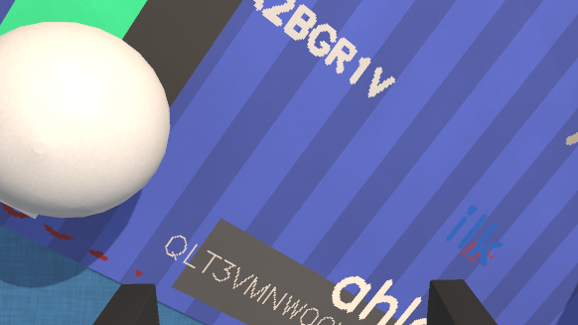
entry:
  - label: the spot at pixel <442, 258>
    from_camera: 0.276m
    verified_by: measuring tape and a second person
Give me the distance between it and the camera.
0.276m

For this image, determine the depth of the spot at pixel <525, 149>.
0.264m

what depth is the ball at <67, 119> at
0.144m

